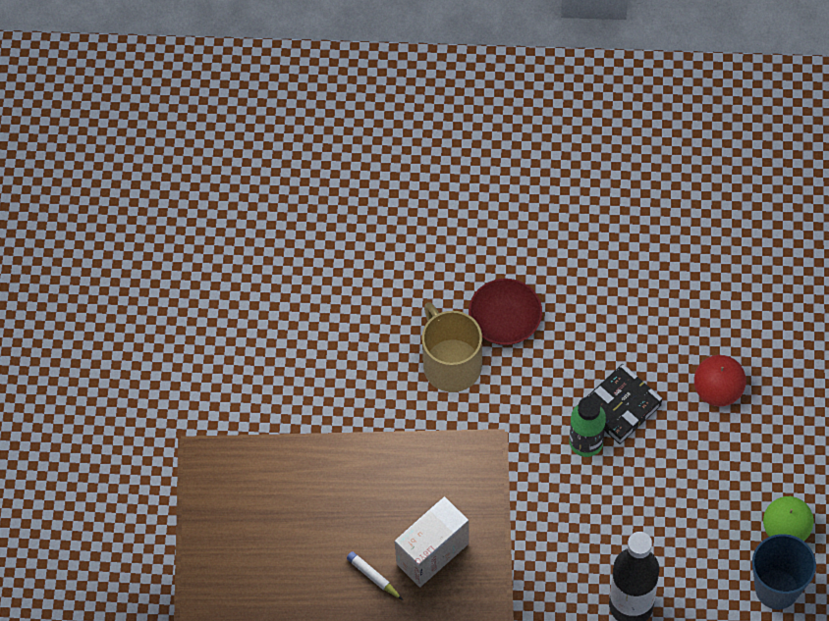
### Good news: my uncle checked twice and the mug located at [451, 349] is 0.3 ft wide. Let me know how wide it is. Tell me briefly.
0.3 ft wide.

